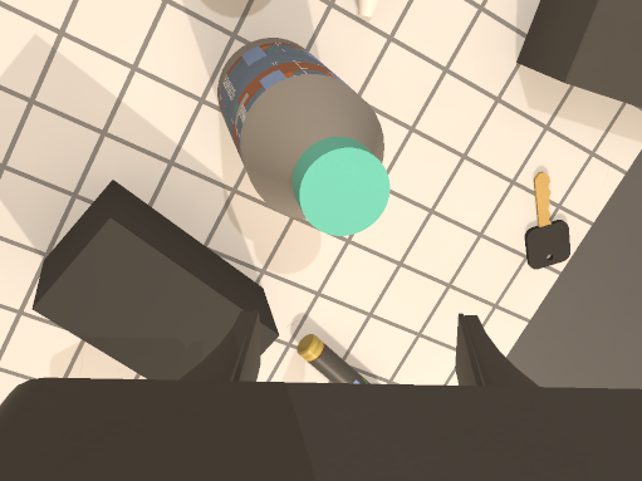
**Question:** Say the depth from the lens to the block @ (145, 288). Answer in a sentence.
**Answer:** In camera coordinates, the block @ (145, 288) has a depth of 356 millimeters.

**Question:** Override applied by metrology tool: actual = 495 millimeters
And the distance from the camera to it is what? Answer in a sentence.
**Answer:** The camera is separated from the block @ (145, 288) by 495 millimeters.

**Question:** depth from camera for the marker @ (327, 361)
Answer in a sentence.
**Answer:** The z-distance from the camera to the marker @ (327, 361) is 609 millimeters.

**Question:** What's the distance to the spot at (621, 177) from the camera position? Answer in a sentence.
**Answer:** Seen from the camera, the spot at (621, 177) lies at a depth of 625 millimeters.

